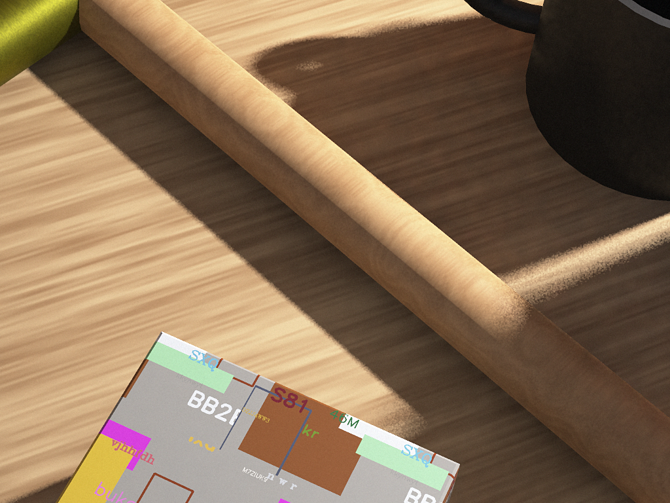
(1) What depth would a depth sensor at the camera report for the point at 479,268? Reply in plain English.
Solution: It's about 457 mm away.
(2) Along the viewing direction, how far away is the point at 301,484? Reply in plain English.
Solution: Roughly 375 mm.
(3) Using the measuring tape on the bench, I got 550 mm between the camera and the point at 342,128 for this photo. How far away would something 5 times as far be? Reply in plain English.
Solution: Going by the figure you gave, it's 2750 mm.
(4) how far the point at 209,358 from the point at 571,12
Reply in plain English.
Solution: Straight line: 175 mm.
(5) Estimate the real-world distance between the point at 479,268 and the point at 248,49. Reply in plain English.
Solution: Straight line: 137 mm.
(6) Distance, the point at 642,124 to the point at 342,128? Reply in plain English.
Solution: It comes to 109 mm.
